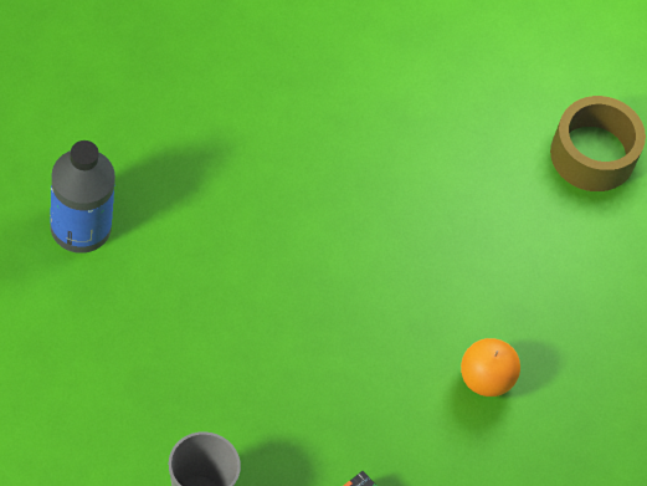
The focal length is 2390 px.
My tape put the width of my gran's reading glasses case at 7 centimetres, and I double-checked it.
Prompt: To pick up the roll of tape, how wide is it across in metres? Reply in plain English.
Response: Roughly 0.1 meters.

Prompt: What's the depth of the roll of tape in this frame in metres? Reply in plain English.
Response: Roughly 2.74 meters.

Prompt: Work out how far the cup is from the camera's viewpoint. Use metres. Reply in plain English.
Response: Its depth is about 2.55 meters.

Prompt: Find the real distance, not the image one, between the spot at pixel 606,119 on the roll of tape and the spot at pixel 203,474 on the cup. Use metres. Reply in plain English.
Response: Just about 0.65 meters.

